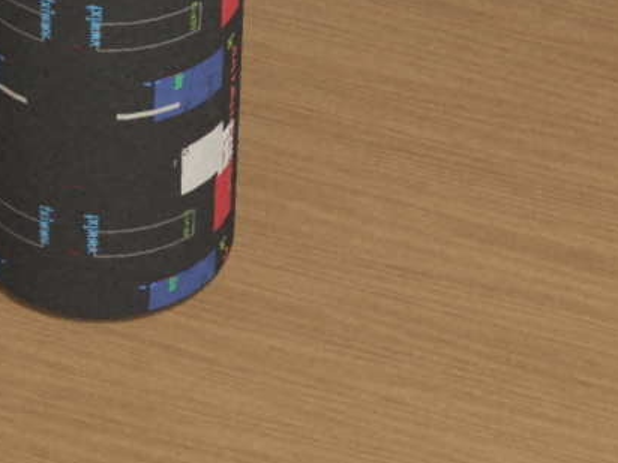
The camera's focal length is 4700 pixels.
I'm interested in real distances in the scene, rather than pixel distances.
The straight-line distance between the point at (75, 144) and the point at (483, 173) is 13.3 cm.
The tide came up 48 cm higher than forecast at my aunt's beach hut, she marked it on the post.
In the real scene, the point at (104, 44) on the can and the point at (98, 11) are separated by 1 cm, point to point.
